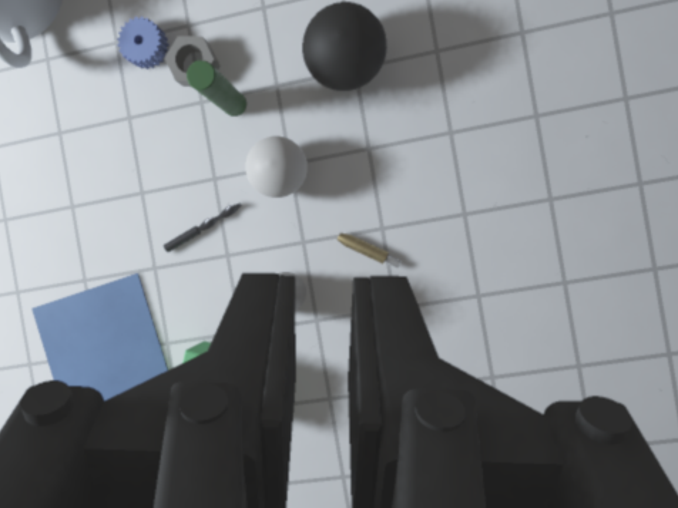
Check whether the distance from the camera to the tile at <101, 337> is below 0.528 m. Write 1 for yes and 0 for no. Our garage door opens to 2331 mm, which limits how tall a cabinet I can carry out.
1.
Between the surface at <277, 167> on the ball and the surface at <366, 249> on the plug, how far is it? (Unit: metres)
0.086
